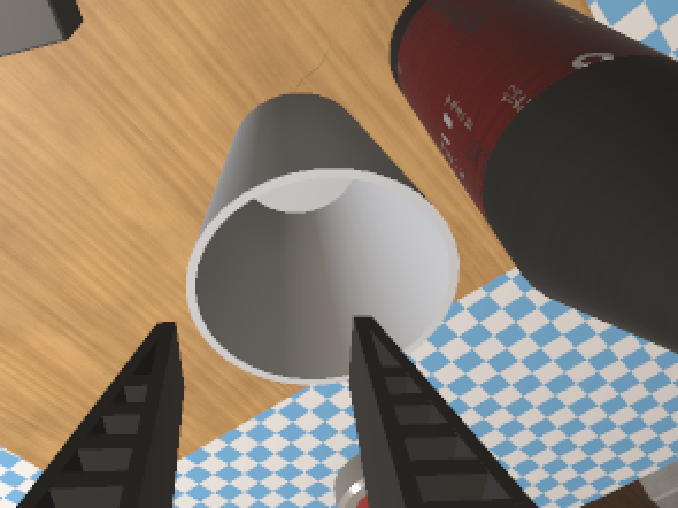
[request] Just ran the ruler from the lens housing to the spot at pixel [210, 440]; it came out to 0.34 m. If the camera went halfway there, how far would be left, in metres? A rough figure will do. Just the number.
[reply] 0.17
